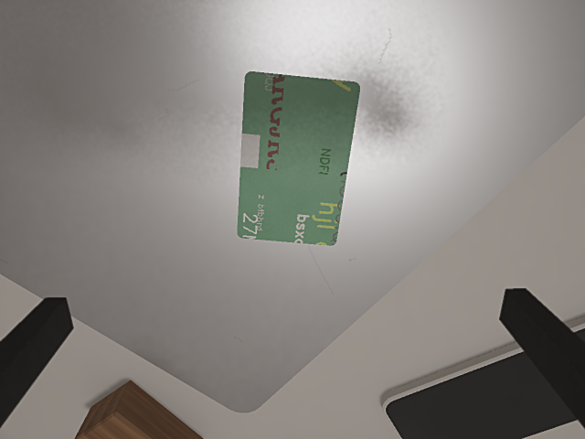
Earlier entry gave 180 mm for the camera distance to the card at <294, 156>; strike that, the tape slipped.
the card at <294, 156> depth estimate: 213 mm
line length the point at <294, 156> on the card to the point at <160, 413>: 190 mm
